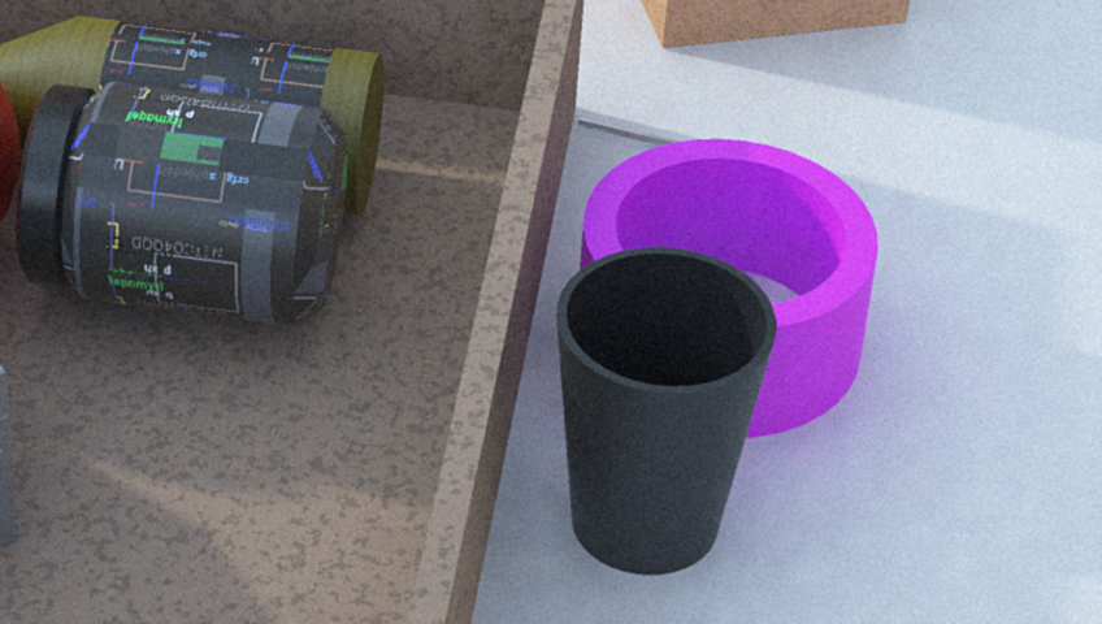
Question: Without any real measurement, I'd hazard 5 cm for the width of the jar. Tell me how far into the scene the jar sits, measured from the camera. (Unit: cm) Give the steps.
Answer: Real size ~ 7.1 cm
Edges: (167, 309), (194, 92)
Apparent size = sqrt((194 - 167)**2 + (309 - 92)**2) = 219 px
Focal length ~ 3340 px
Distance from the camera = focal length * real size / apparent size = 3340 * 7.1 / 219 = 108.3 cm
